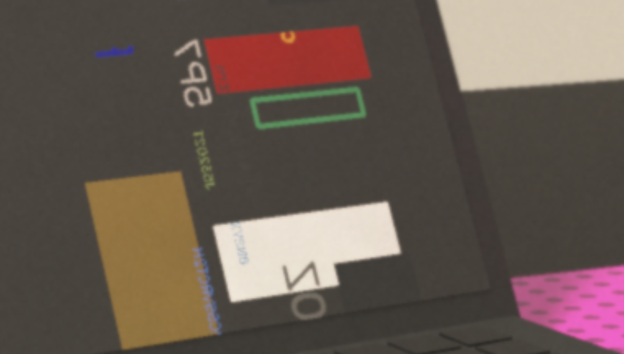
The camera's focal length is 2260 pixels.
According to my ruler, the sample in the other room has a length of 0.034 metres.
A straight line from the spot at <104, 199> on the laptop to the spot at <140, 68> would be 0.044 metres long.
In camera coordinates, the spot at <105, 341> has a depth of 0.647 metres.
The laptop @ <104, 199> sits 0.66 metres from the camera.
